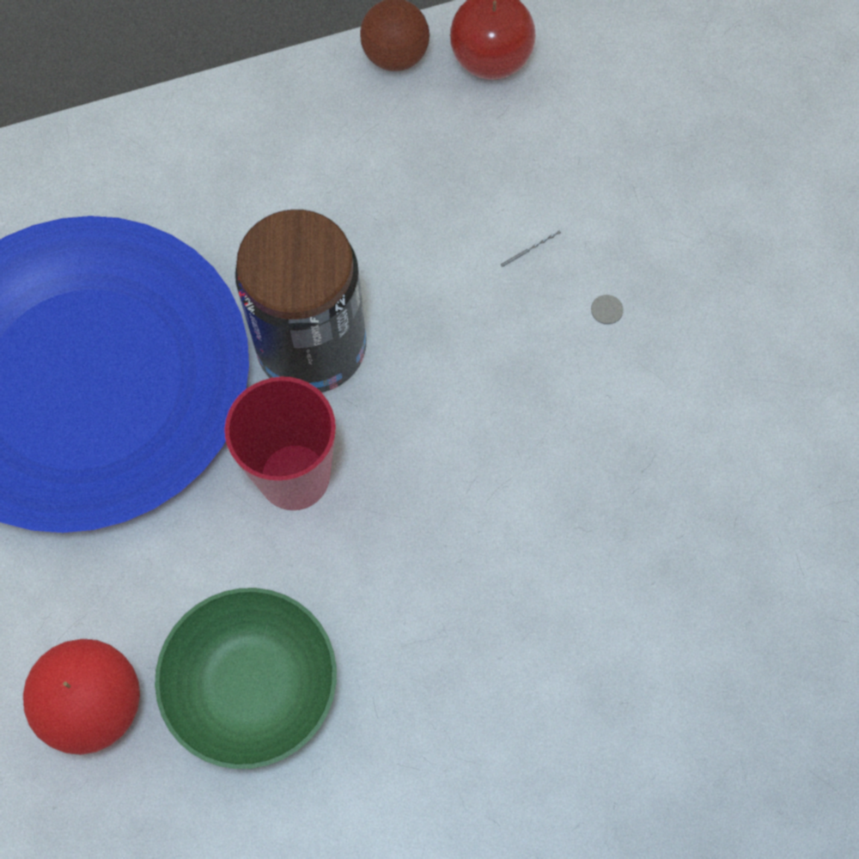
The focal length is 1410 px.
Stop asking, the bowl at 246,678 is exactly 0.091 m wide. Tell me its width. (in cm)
9.1 centimeters
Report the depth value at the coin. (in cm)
80.3 centimeters
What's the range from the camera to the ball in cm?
82.7 centimeters
